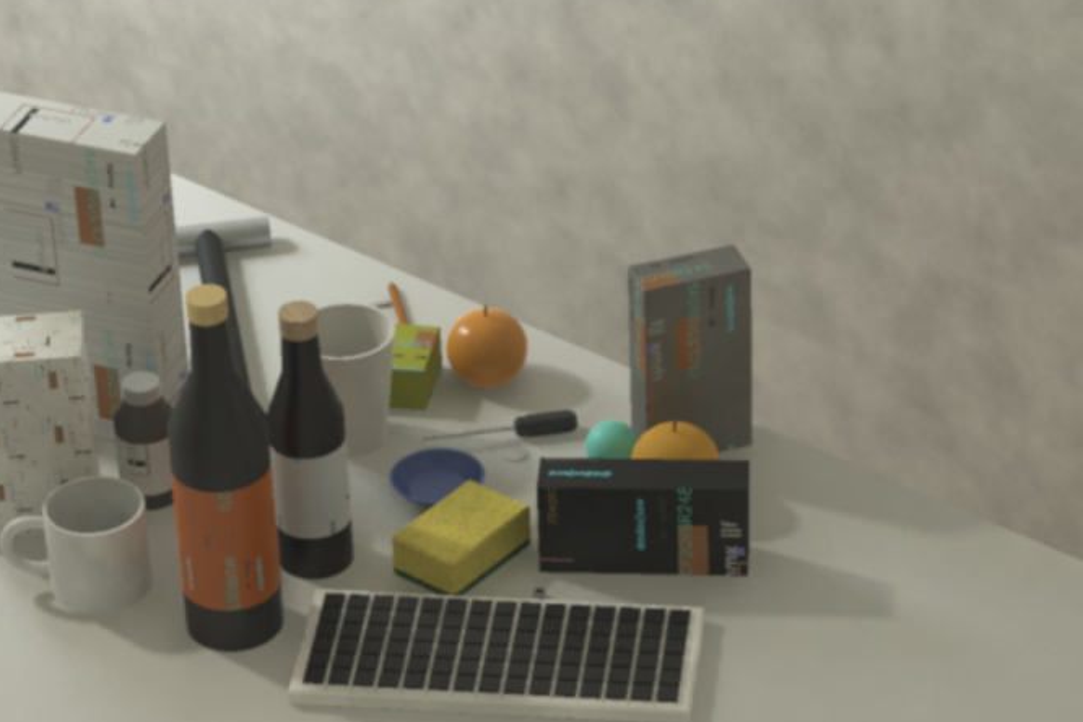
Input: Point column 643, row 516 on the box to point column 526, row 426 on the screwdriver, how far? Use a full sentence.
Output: A straight line from point column 643, row 516 on the box to point column 526, row 426 on the screwdriver would be 21 centimeters long.
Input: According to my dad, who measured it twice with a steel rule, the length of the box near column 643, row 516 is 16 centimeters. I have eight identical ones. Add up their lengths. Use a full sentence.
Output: That would be 128 centimeters.
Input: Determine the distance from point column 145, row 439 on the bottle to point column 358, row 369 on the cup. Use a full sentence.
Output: The distance from point column 145, row 439 on the bottle to point column 358, row 369 on the cup is 18 centimeters.
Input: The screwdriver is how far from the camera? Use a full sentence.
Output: The distance between the lens and the screwdriver is 345 centimeters.
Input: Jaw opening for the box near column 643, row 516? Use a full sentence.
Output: The box near column 643, row 516 has a width of 9 centimeters.
